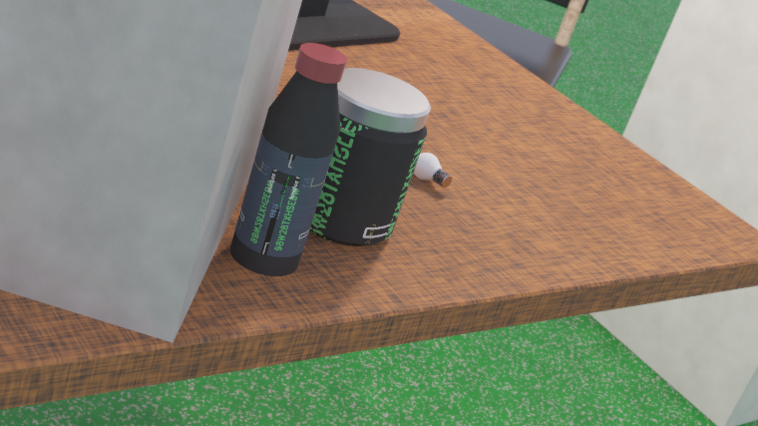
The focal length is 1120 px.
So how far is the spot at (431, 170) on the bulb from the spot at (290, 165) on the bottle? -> 243 millimeters
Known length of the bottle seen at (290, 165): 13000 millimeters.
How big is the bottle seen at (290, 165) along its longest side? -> About 154 millimeters, going by the photo. Is 13000 millimeters a typo?
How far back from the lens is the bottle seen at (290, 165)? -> 691 millimeters
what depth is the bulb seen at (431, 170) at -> 910 millimeters
